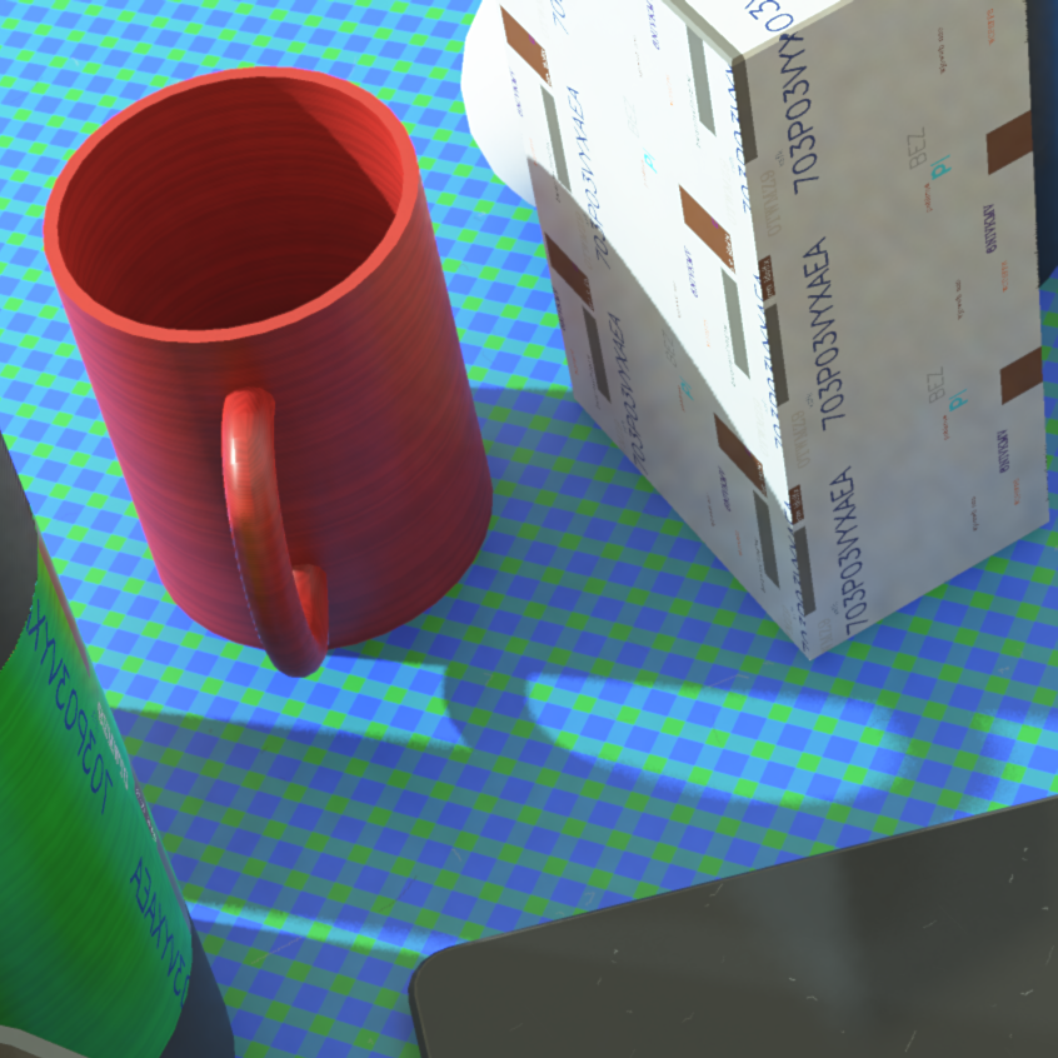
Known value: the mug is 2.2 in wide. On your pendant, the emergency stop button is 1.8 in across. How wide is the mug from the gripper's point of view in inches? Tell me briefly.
2.2 in wide.

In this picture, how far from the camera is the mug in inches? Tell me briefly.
20.1 in from the camera.

